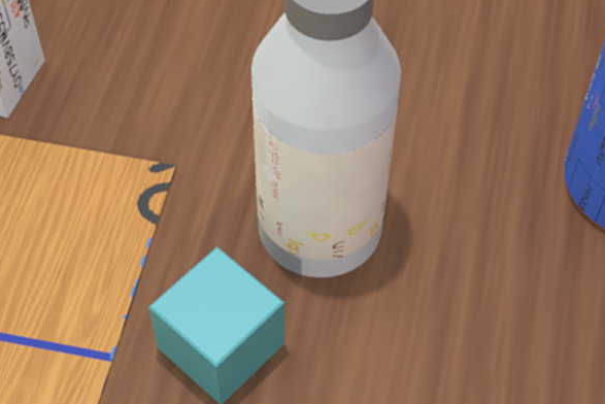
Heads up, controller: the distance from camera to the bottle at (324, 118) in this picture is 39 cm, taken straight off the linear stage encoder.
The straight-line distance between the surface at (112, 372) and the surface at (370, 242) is 11.7 cm.
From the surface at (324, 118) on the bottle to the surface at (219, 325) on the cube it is 9.1 cm.
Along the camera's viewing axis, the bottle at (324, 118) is 39 cm out.
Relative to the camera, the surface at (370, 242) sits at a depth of 47.4 cm.
